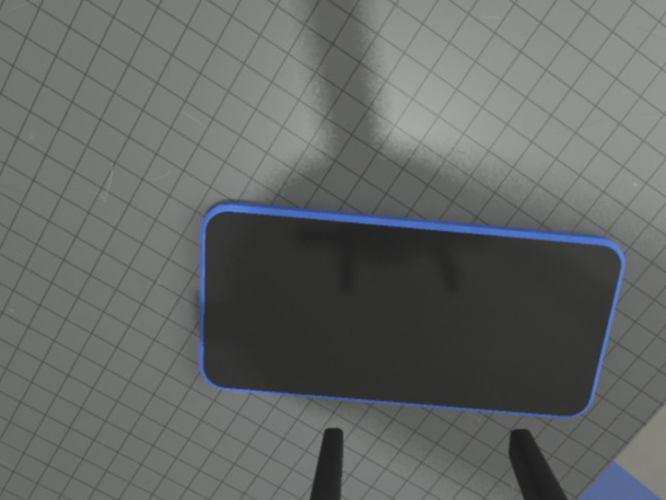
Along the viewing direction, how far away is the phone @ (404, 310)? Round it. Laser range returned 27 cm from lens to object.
According to the information above, 27 cm.
